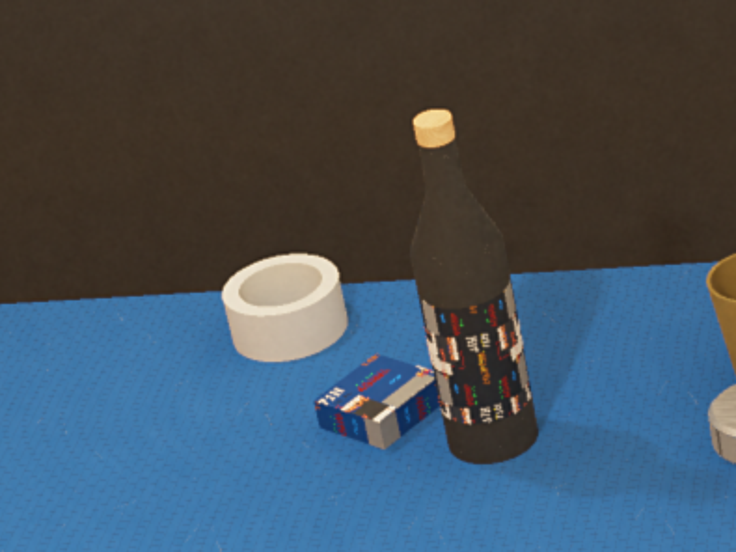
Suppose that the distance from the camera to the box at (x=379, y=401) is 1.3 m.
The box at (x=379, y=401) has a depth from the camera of 1.3 m.
